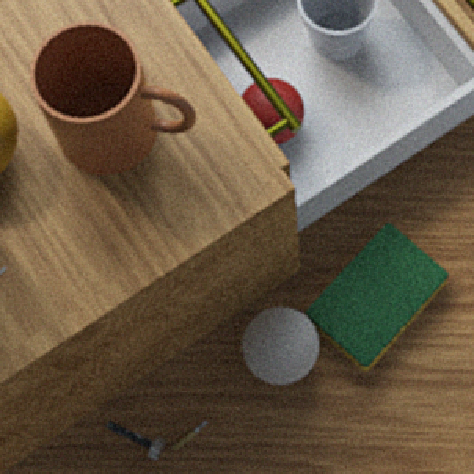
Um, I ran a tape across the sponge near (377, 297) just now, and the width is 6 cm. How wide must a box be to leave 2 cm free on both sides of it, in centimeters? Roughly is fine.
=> 10 cm
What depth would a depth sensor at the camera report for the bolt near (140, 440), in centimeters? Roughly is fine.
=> 96 cm
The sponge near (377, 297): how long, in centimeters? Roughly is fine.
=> 9 cm
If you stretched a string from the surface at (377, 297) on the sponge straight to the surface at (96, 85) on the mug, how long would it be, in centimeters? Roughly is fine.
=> 26 cm
